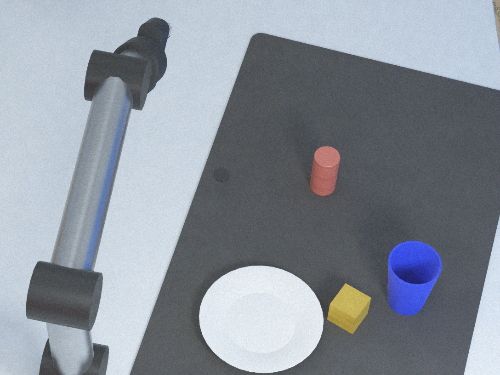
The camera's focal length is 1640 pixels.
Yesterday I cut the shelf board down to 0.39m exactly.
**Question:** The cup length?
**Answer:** 0.11m

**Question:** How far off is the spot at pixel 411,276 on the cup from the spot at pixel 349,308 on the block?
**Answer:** 0.12m

